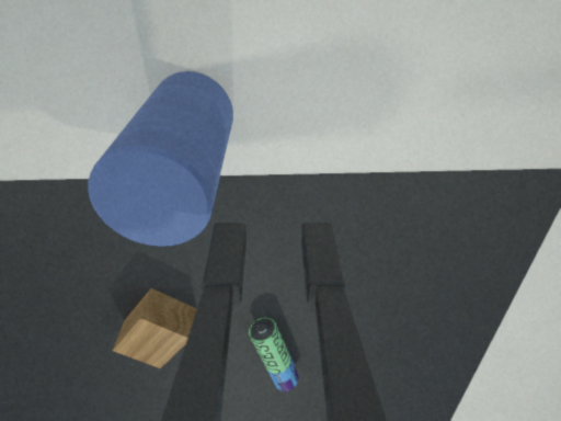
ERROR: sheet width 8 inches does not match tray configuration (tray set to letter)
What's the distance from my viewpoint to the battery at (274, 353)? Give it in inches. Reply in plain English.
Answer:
10.9 inches from the camera.
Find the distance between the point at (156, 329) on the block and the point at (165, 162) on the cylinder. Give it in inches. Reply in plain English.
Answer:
Approximately 6.7 inches.
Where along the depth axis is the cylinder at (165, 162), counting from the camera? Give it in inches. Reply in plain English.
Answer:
Looks like 4.5 inches.
